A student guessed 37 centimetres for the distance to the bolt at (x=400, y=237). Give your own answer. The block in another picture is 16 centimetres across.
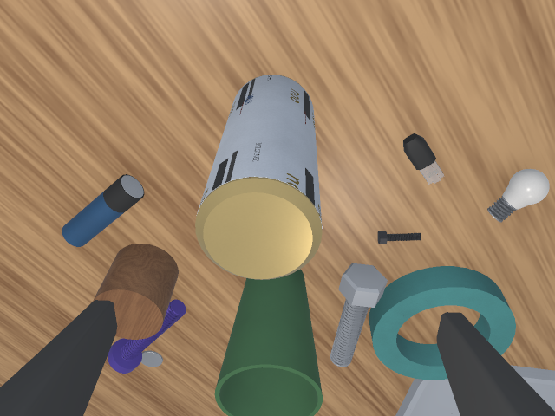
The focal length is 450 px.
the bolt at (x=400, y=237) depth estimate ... 34 centimetres
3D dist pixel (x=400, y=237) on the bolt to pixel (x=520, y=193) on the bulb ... 9 centimetres
